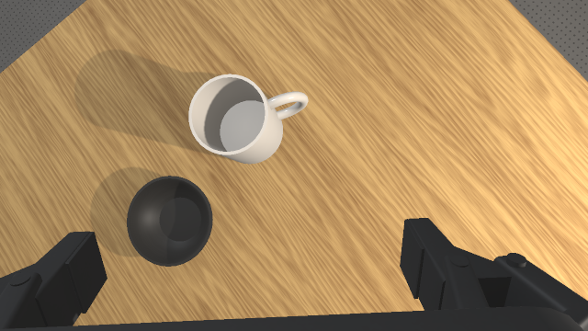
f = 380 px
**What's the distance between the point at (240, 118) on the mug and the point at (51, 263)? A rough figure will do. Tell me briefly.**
Straight line: 34 cm.

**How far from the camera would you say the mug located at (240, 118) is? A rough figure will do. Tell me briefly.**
Around 44 cm.

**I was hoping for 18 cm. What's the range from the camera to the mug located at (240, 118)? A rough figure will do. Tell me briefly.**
44 cm, roughly.

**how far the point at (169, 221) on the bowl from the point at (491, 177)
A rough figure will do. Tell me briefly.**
~36 cm

